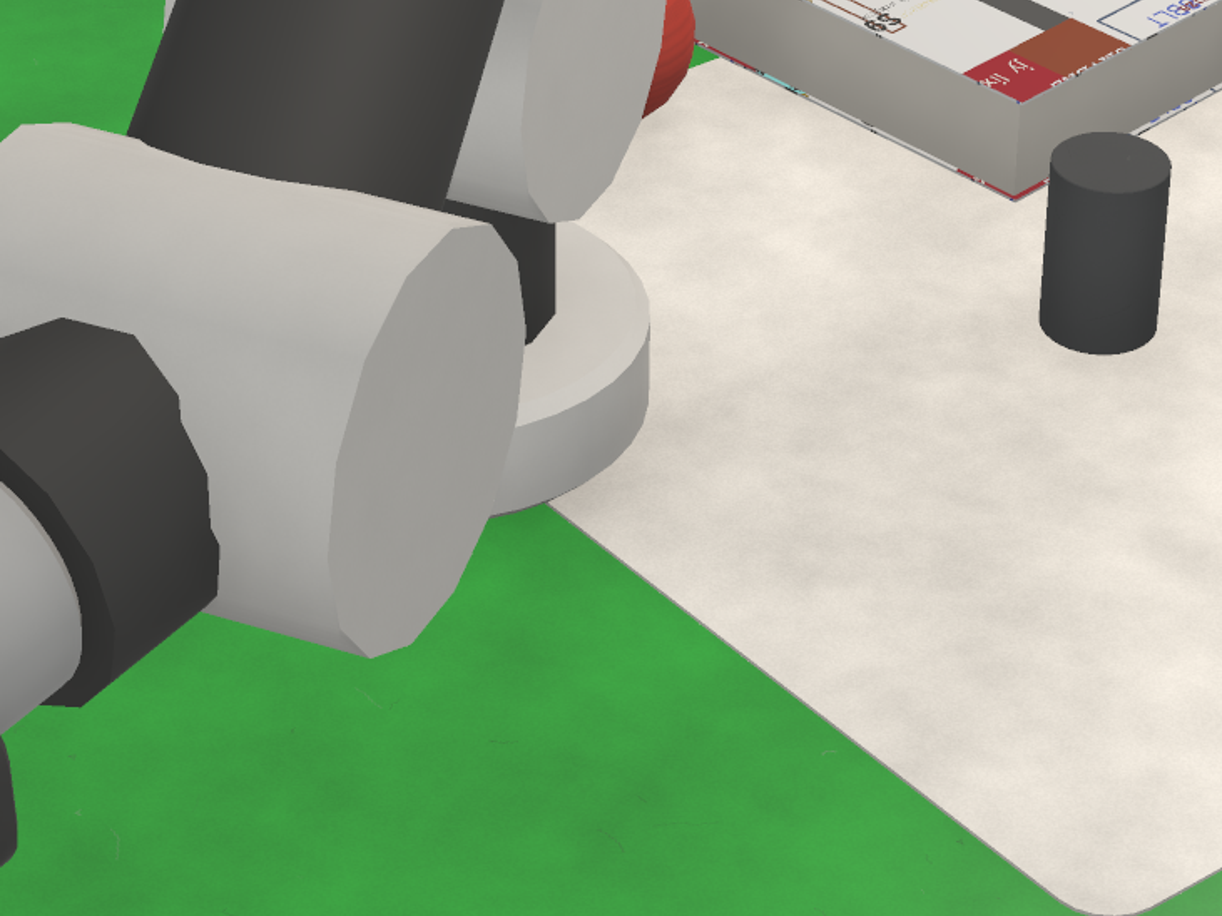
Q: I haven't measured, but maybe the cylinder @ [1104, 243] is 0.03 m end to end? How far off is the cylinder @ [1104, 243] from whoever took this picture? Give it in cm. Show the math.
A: True size ≈ 6.4 cm
Edges: (1095, 354), (1113, 132)
Size in the image = √((1113 − 1095)² + (354 − 132)²) = 223 px
Focal length ≈ 4150 px
Depth = focal length × true size / size in the image = 4150 × 6.4 / 223 = 119.1 cm
